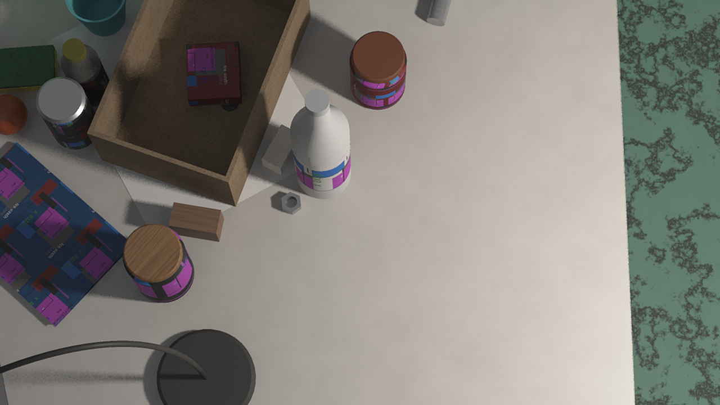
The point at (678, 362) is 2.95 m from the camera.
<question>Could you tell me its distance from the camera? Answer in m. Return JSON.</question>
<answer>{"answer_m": 2.95}</answer>
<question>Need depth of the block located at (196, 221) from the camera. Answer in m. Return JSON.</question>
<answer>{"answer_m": 2.1}</answer>
